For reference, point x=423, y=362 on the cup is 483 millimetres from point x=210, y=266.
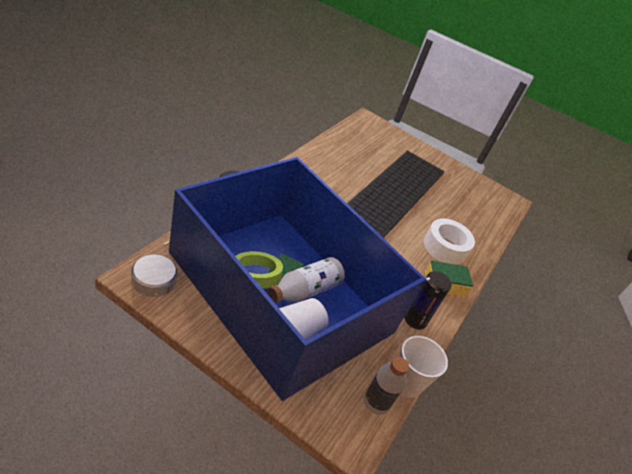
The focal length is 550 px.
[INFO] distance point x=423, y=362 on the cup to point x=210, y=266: 483 millimetres.
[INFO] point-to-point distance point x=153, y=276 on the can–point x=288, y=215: 404 millimetres.
